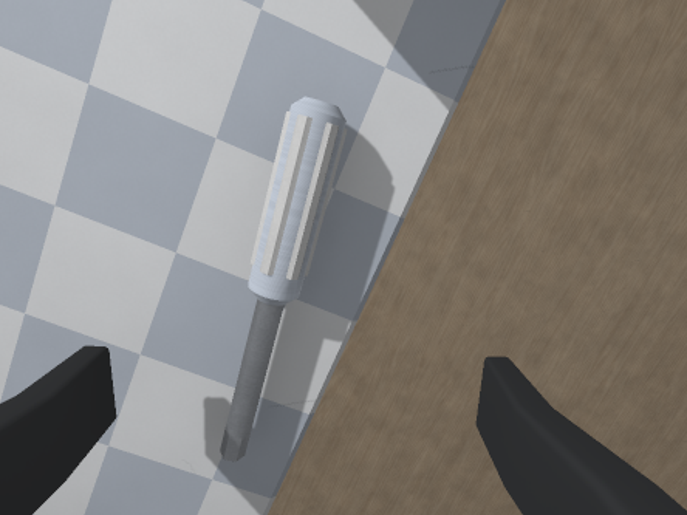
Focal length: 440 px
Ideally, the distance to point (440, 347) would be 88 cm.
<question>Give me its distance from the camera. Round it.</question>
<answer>109 cm</answer>
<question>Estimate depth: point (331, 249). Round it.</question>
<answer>14 cm</answer>
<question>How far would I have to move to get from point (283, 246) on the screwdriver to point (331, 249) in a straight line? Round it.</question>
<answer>2 cm</answer>
